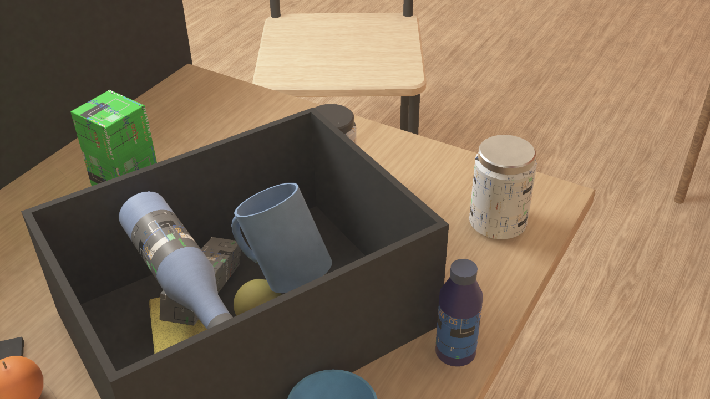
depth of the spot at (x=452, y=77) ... 2909 mm
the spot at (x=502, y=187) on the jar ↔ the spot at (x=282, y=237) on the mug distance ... 326 mm
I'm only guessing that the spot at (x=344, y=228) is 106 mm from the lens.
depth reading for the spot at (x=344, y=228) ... 1138 mm
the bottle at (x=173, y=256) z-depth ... 882 mm
